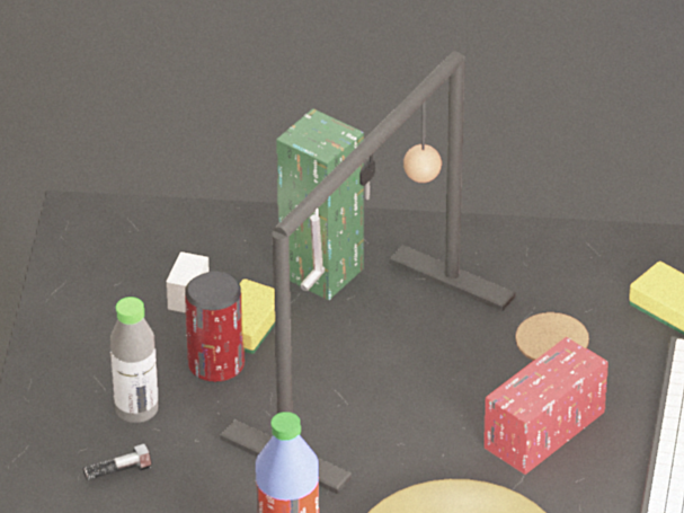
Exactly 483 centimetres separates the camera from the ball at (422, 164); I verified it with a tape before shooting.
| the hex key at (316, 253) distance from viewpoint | 464 centimetres. |
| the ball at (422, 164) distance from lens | 483 centimetres. |
